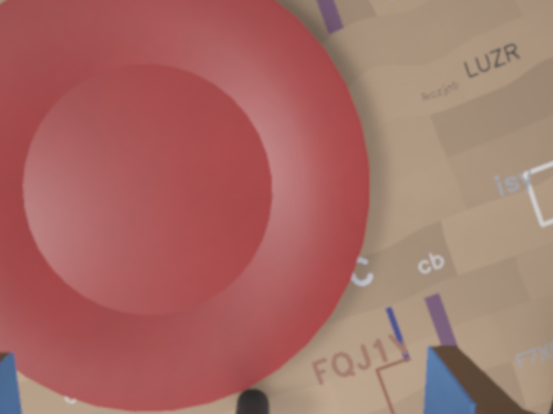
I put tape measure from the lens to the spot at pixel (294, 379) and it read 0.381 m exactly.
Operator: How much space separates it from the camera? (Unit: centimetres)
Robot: 38.1 cm.
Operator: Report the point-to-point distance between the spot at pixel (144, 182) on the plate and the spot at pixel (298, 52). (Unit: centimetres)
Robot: 14.3 cm.
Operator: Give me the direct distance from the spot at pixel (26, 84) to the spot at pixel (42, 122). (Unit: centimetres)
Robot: 2.8 cm.
